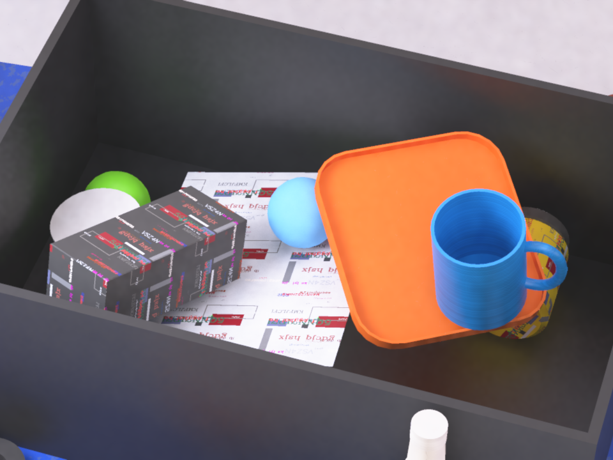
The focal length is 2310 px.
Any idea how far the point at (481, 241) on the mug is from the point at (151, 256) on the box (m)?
0.3
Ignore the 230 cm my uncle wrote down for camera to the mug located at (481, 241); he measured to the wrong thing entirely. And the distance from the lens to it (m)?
2.11
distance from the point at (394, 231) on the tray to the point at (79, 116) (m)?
0.38
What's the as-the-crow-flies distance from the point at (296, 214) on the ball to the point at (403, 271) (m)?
0.11
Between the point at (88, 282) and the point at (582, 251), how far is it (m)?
0.54
